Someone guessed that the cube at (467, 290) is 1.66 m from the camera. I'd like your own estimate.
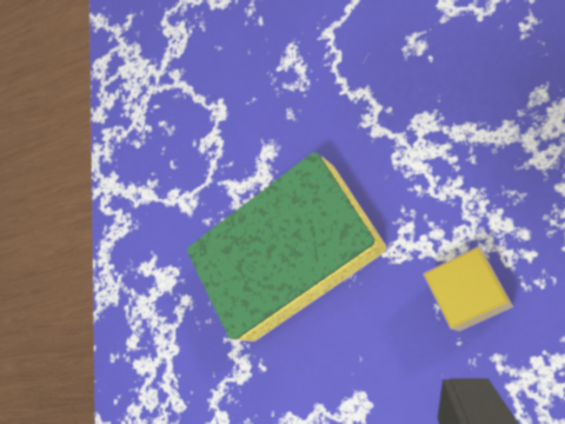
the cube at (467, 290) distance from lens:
0.31 m.
